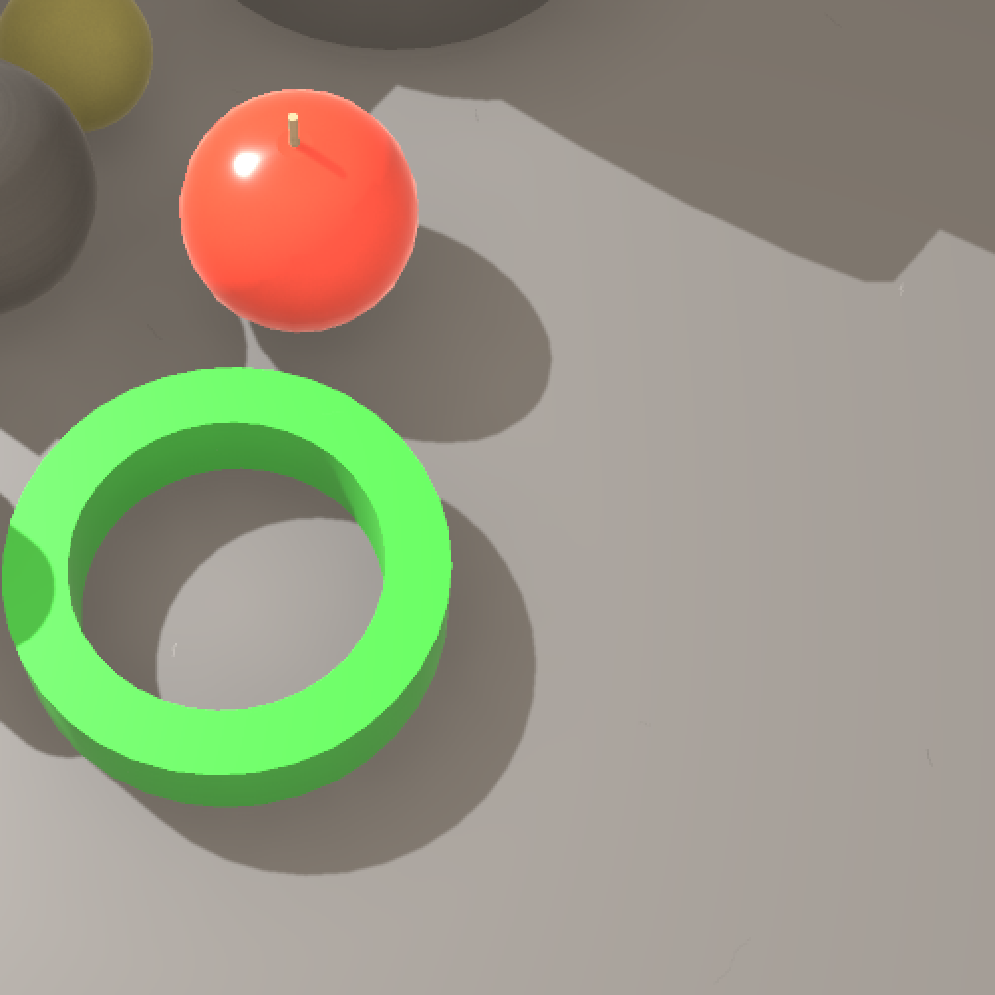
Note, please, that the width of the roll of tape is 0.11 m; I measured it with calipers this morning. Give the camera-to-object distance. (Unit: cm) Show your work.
Physical span ≈ 11.0 cm (from the question)
Endpoints: (2, 587), (449, 587)
Apparent span = 449 - 2 = 447 px
Focal length ≈ 1910 px
Depth = focal length × physical span / apparent span = 1910 × 11.0 / 447 = 47.0 cm
